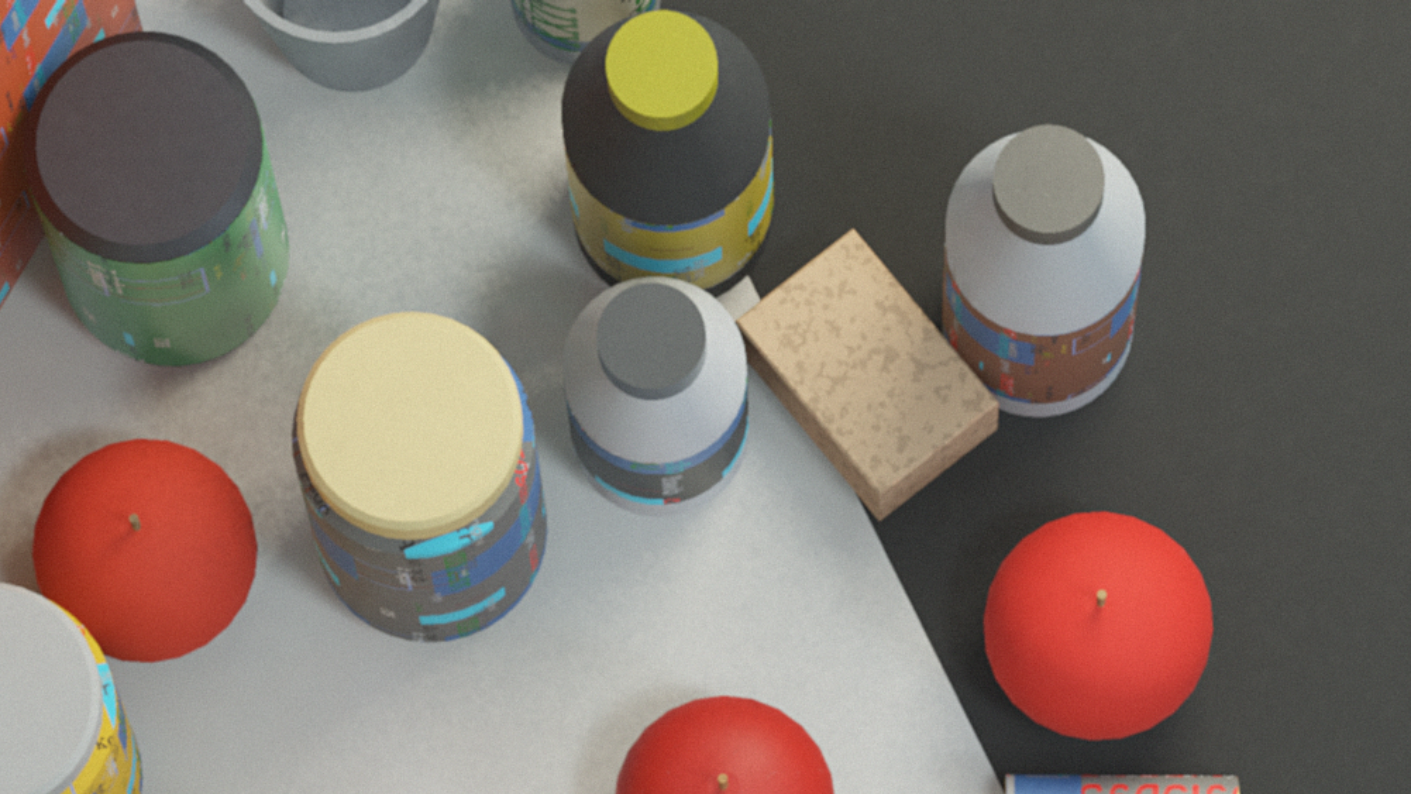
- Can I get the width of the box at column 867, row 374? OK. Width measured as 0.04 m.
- 0.04 m
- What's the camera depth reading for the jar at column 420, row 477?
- about 2 m
